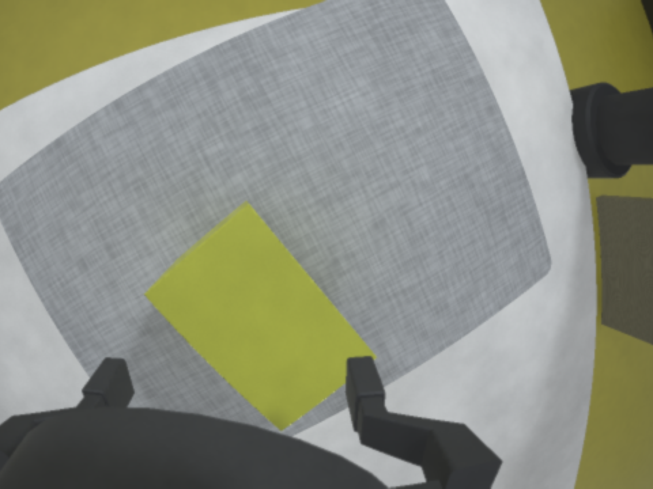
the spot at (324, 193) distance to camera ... 237 mm
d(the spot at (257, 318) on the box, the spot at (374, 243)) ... 120 mm
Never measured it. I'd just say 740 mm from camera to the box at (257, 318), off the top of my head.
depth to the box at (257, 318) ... 150 mm
